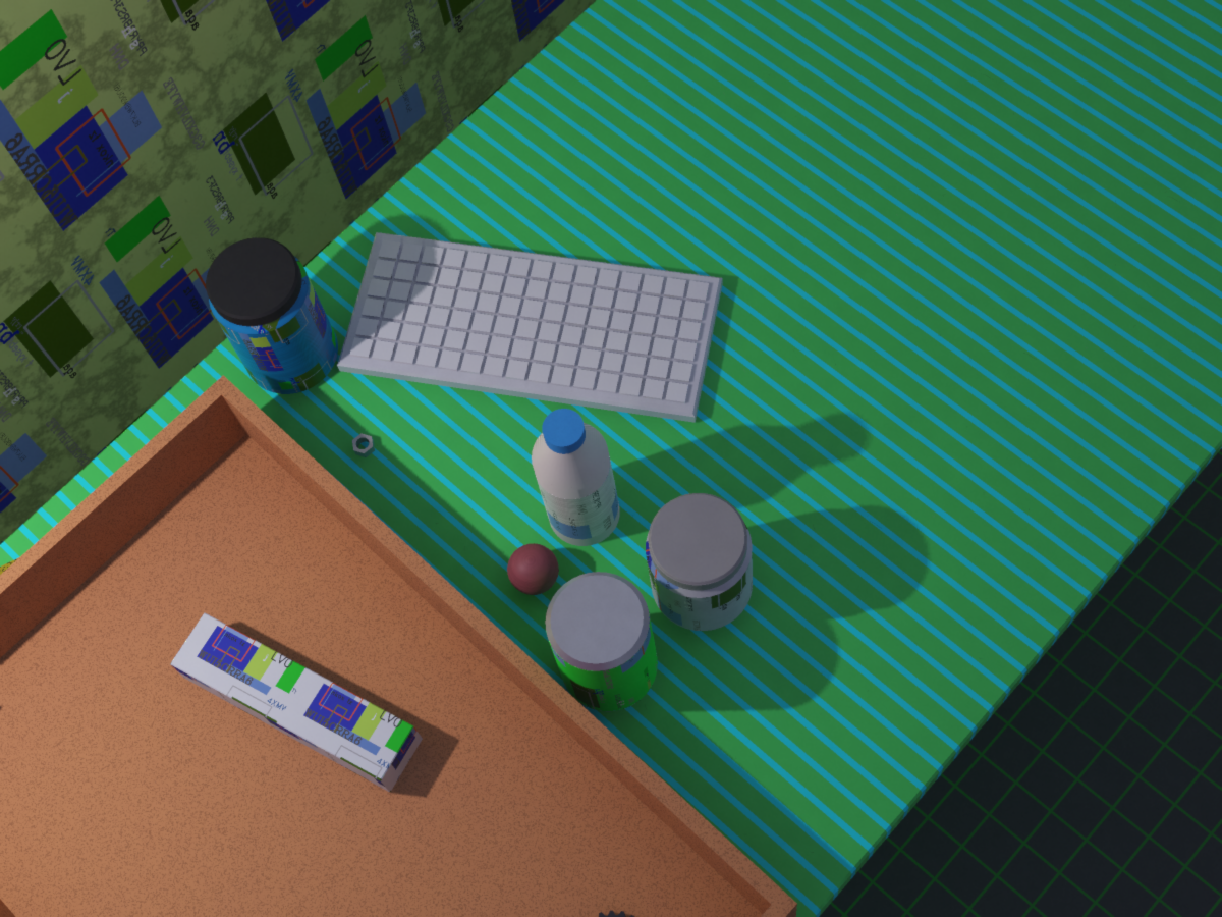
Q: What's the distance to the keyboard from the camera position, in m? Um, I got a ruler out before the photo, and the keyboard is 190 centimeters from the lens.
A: 1.9
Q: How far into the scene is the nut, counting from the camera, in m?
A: 1.87
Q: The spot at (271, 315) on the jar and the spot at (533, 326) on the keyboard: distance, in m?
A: 0.29
